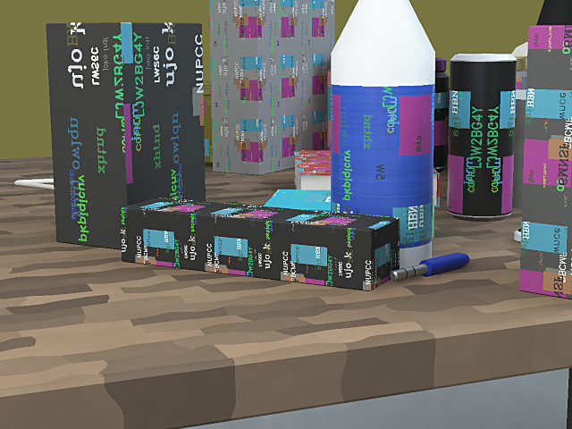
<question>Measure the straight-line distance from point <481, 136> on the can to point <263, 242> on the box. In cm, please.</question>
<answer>25.6</answer>
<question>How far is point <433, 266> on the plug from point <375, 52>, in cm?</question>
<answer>13.9</answer>
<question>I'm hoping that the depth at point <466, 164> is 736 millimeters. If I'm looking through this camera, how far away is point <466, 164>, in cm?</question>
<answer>80.8</answer>
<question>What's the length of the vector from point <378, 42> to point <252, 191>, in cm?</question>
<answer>37.6</answer>
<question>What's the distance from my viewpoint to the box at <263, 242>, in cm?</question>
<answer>62.6</answer>
